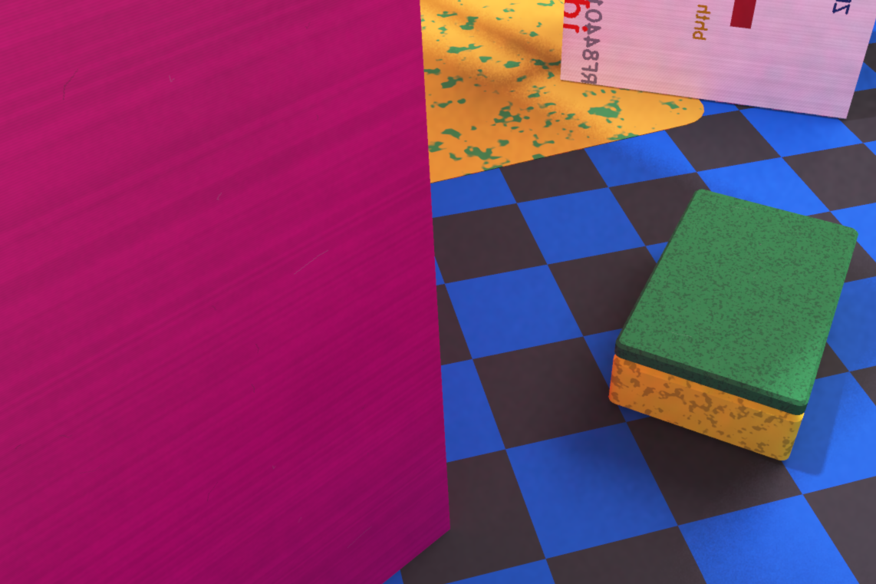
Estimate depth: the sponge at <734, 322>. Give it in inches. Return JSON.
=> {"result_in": 11.1}
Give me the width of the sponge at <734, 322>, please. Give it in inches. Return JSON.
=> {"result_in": 2.2}
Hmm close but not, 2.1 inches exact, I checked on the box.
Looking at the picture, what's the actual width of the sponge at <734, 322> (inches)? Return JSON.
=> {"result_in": 2.1}
